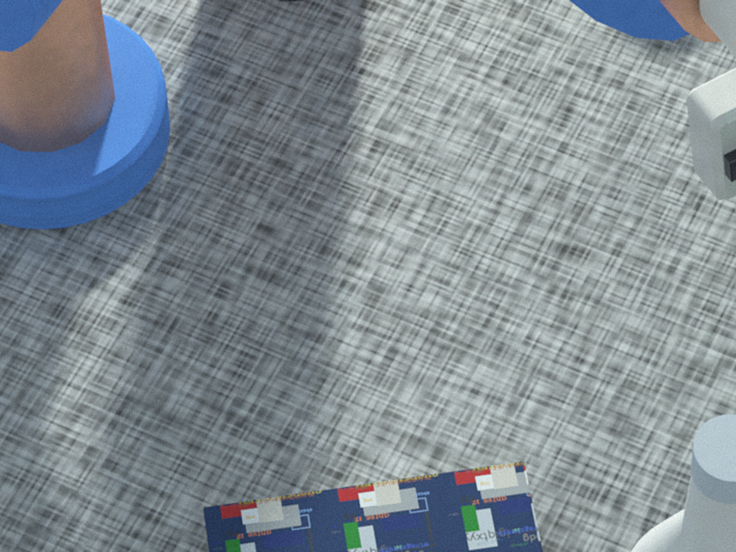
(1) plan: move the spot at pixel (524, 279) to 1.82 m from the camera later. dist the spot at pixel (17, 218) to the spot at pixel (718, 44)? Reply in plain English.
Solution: Roughly 0.39 m in a straight line.
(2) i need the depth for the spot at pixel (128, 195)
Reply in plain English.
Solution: Looks like 1.65 m.
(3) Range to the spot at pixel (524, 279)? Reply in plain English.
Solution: That's 1.62 m.
